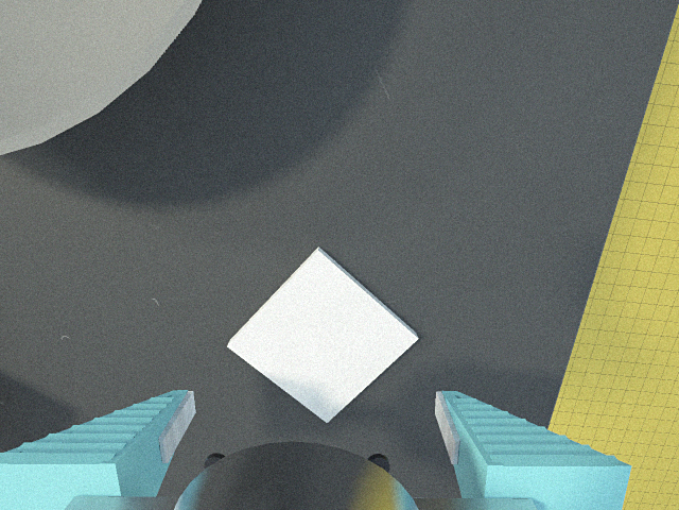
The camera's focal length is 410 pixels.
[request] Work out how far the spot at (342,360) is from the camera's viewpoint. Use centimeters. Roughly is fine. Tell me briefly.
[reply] Roughly 17 cm from the viewpoint.
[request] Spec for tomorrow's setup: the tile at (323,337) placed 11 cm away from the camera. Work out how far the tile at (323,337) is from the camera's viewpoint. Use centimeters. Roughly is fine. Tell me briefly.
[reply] Approximately 16 cm.
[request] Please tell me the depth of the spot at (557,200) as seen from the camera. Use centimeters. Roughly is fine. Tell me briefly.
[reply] Looks like 15 cm.
